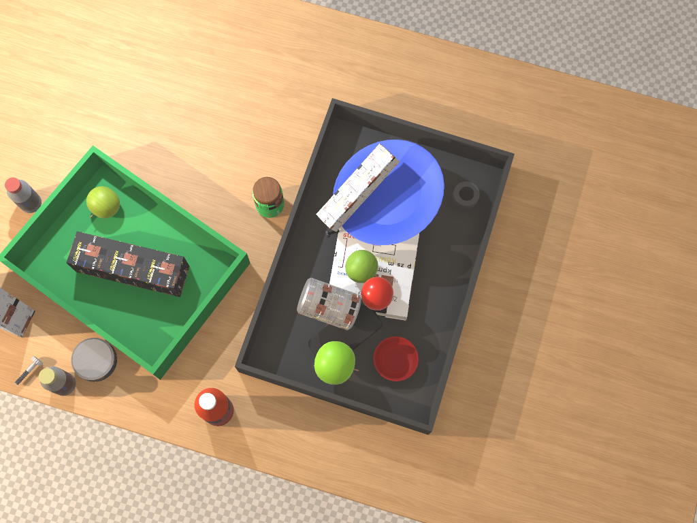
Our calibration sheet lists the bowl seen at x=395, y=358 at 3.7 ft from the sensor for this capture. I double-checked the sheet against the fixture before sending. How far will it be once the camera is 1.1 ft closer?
2.6 ft
